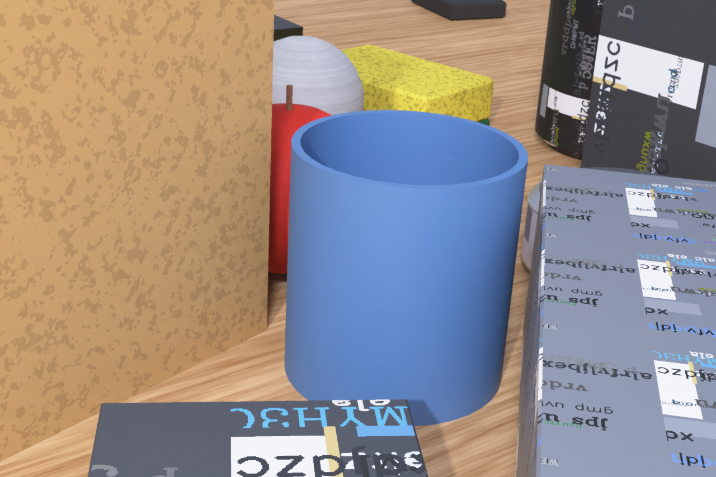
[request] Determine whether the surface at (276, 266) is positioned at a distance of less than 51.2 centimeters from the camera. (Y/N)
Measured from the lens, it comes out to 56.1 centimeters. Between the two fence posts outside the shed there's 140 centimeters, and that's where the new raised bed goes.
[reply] N
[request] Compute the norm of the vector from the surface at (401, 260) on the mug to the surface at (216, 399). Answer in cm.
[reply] 10.6
